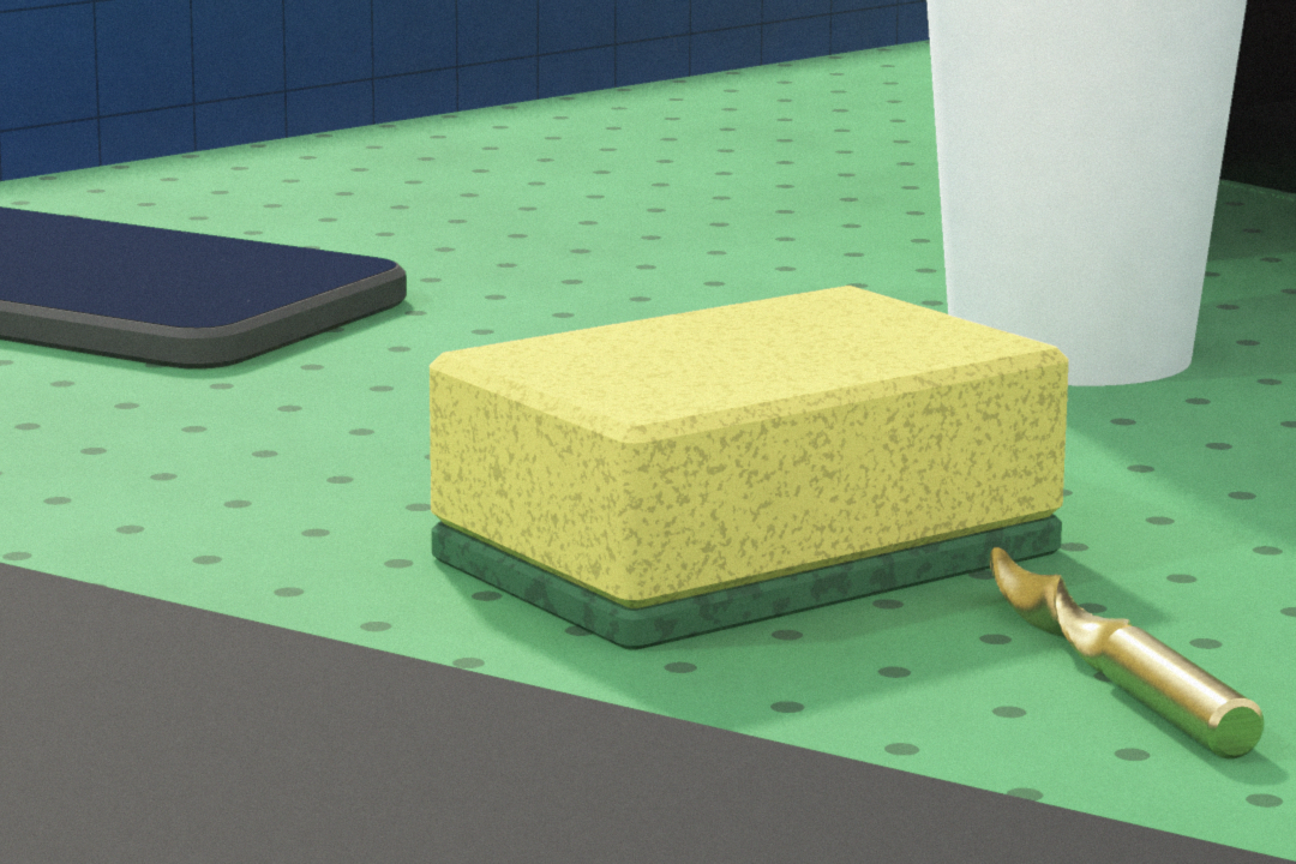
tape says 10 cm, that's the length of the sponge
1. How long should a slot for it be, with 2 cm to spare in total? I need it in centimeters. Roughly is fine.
12 cm
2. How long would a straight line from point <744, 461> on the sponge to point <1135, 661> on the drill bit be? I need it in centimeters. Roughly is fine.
7 cm
